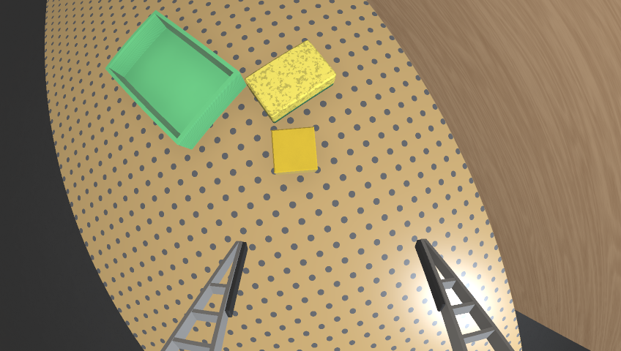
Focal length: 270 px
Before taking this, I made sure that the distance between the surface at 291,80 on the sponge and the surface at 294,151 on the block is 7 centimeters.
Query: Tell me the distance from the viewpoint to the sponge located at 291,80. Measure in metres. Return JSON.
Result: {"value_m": 0.243}
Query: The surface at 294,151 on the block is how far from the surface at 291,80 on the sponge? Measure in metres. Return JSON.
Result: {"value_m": 0.07}
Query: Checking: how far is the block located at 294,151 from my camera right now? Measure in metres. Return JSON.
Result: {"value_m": 0.229}
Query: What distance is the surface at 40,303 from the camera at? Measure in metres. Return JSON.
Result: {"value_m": 0.757}
